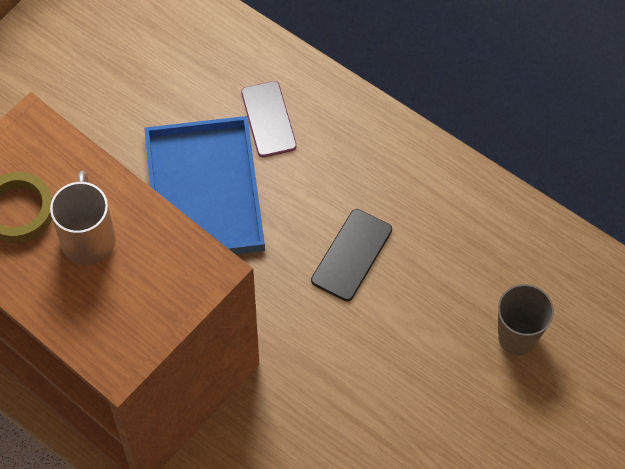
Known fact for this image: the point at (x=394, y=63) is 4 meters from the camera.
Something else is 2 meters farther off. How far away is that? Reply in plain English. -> Going by the figure you gave, it's 6 meters.
